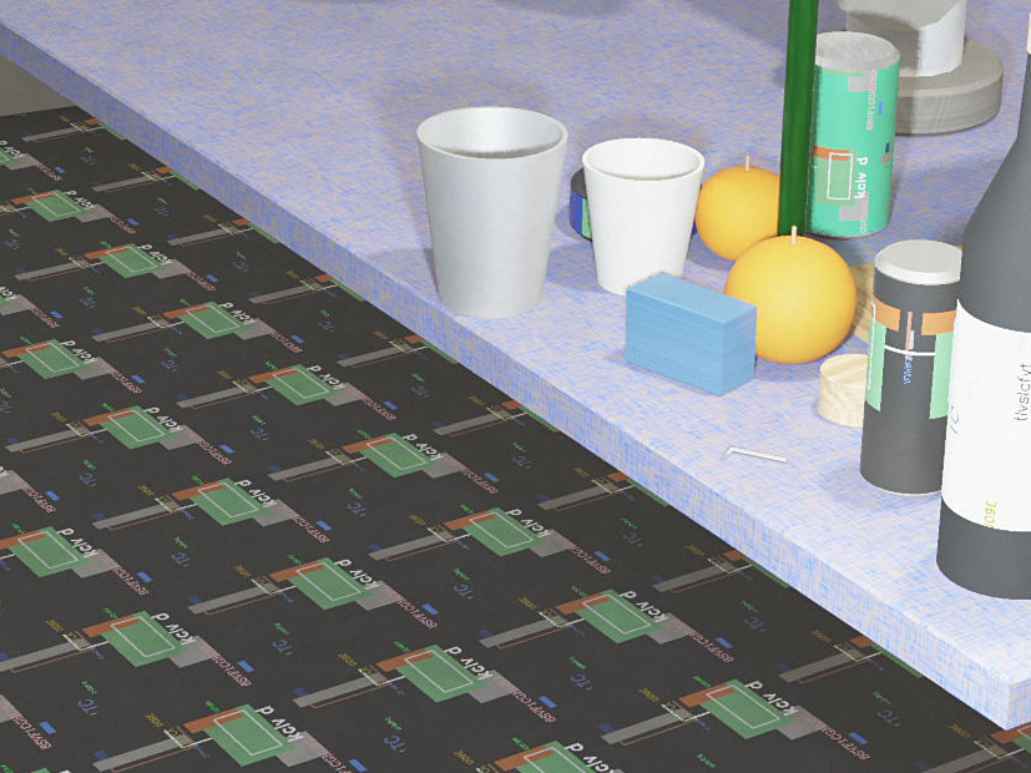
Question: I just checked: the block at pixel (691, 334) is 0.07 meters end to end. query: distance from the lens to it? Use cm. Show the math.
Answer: Real size ≈ 7.0 cm (given)
Opposite edges: (626, 312), (754, 356)
Size in pixels = √((754 - 626)² + (356 - 312)²) = 135 px
Focal length ≈ 3170 px
Depth = focal length × real size / size in pixels = 3170 × 7.0 / 135 = 164.4 cm
